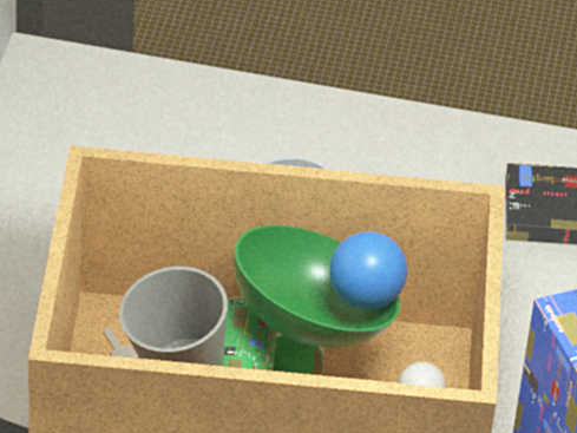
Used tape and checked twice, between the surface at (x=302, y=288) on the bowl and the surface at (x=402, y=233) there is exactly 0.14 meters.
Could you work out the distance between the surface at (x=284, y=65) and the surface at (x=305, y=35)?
0.1 meters
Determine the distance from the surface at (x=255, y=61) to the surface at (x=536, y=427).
2.64 meters
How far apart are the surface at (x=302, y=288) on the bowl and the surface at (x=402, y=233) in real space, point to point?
0.14 meters
